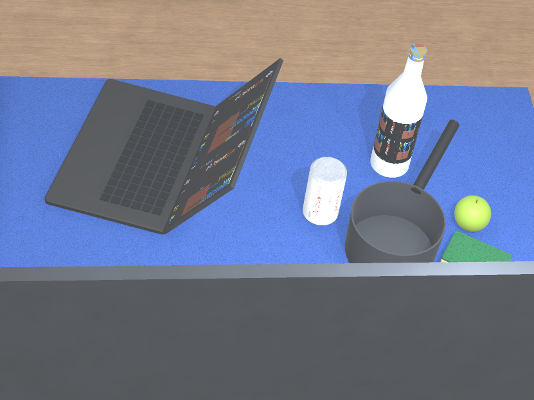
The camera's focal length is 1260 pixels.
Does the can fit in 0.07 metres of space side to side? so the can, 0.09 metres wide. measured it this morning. no
